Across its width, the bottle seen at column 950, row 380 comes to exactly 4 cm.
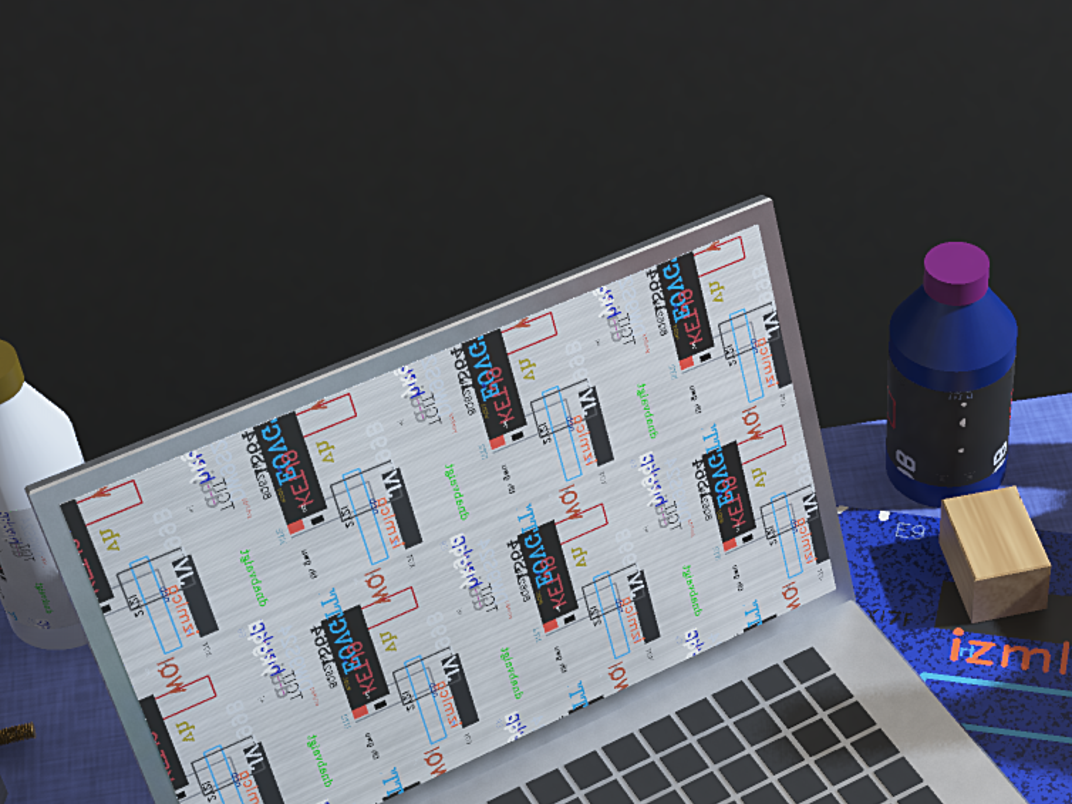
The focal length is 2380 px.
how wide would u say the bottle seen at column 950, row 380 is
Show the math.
True size = 4.0 cm, as given
There's nothing to calculate: the width is 4.0 cm.
